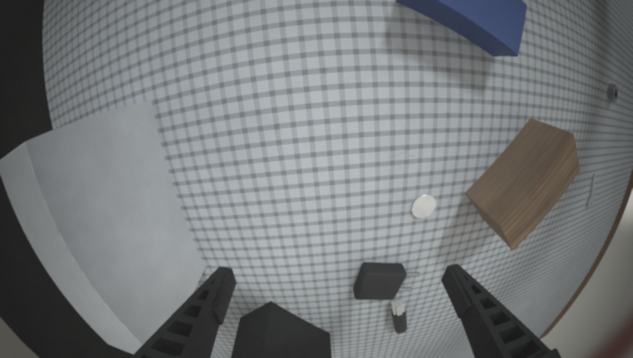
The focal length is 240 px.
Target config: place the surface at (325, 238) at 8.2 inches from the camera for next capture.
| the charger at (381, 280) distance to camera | 6.7 inches |
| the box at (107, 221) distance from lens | 3.3 inches |
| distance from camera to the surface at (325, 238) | 6.7 inches |
